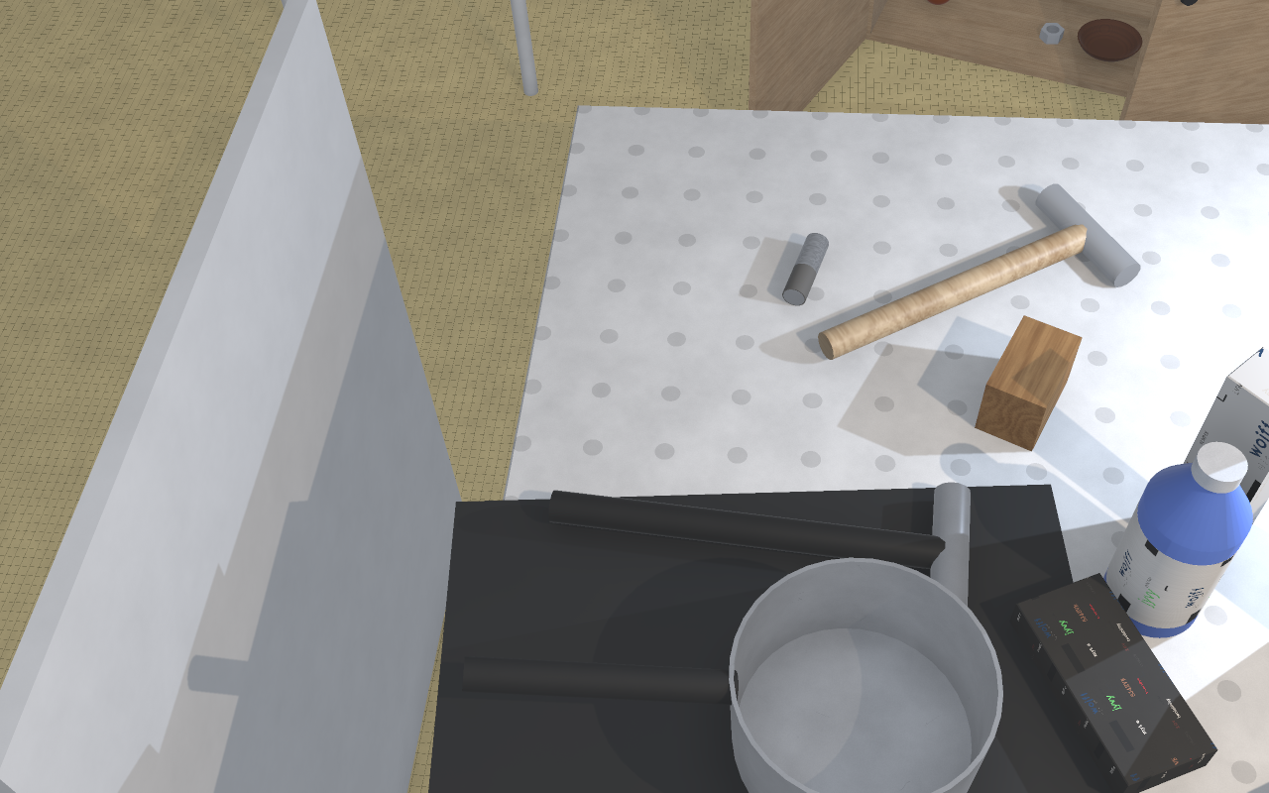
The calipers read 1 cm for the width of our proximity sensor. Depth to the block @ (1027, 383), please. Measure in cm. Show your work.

Physical span ≈ 5.1 cm
Edge pixels: (997, 366), (1058, 397)
Span in the image = √((1058 - 997)² + (397 - 366)²) = 68 px
Focal length ≈ 1320 px
Distance = focal length × physical span / span in the image = 1320 × 5.1 / 68 = 99.0 cm
